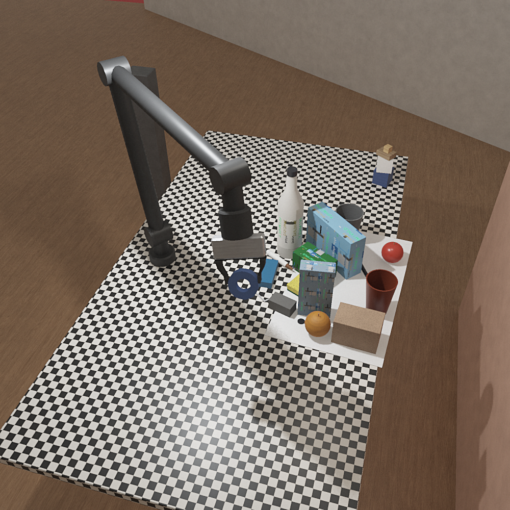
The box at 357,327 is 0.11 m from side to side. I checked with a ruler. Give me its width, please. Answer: 0.11 m wide.
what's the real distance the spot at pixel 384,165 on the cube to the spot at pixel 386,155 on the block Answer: I get 0.04 m.
